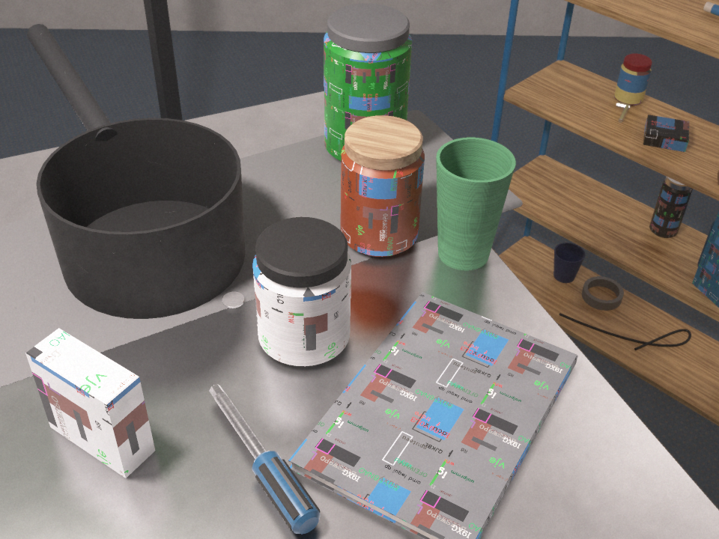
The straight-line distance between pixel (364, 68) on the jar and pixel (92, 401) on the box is 42 cm.
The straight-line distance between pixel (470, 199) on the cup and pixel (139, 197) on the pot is 33 cm.
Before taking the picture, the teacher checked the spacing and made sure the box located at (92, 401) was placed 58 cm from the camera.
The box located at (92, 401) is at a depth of 58 cm.
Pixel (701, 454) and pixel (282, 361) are 137 cm apart.
